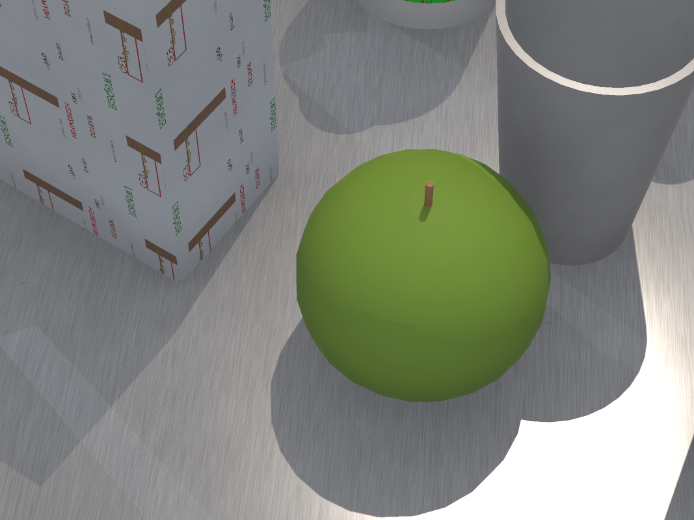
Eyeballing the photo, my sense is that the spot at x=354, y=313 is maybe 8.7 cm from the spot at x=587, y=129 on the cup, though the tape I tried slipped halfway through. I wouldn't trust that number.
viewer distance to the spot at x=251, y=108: 52.1 cm
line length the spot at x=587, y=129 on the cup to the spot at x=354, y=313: 9.4 cm
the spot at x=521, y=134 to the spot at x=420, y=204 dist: 5.2 cm
